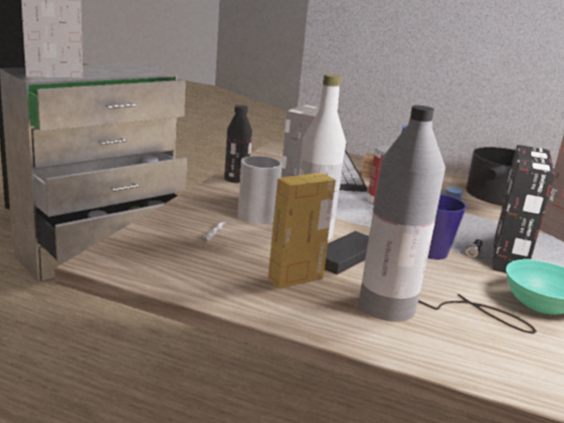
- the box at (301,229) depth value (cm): 97.4
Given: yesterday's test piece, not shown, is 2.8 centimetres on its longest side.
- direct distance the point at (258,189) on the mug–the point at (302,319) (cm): 35.1
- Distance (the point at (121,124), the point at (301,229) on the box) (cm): 169.5
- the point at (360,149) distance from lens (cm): 194.5
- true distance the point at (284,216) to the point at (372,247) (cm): 14
